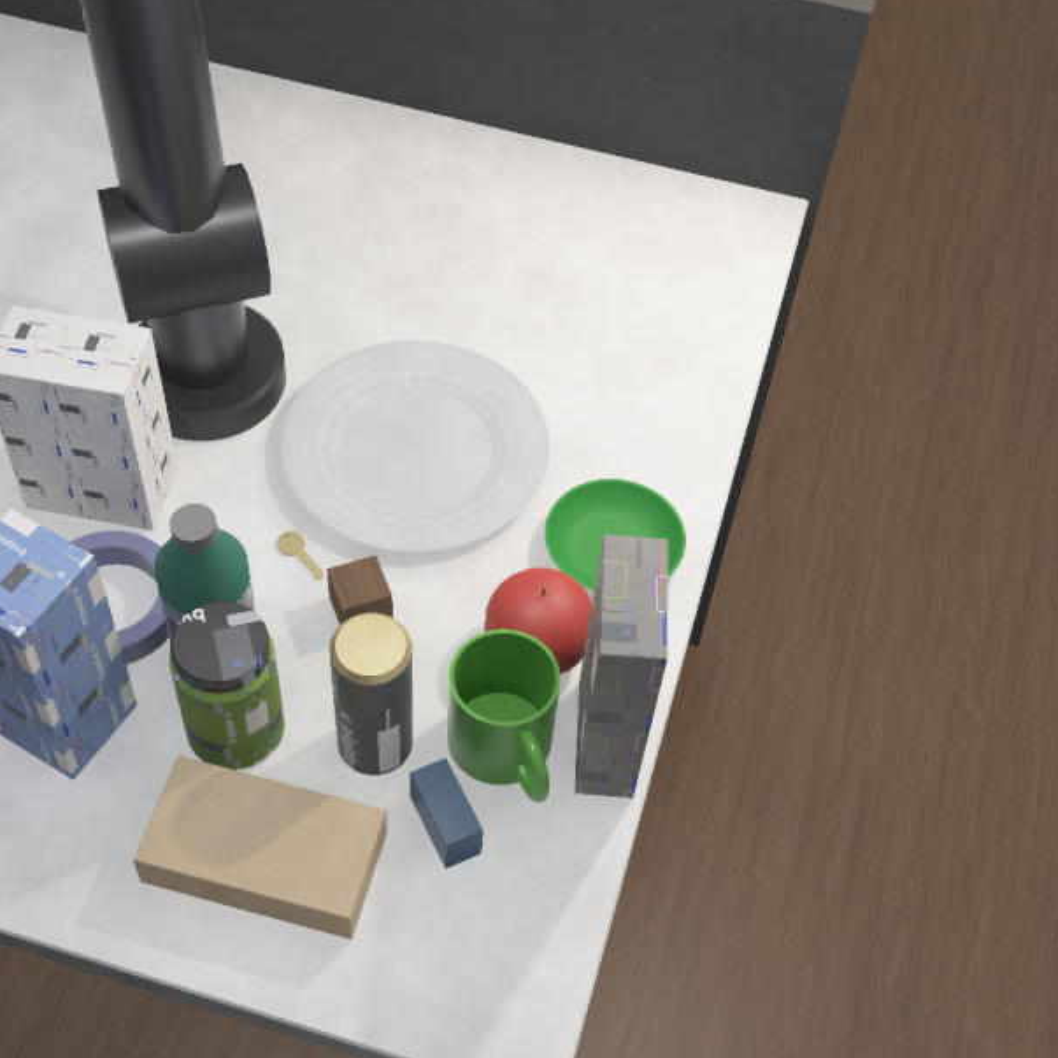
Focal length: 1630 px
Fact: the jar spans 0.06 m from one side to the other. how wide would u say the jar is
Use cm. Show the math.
True size = 6.0 cm (given)
No estimate is needed, so the answer is 6.0 cm.
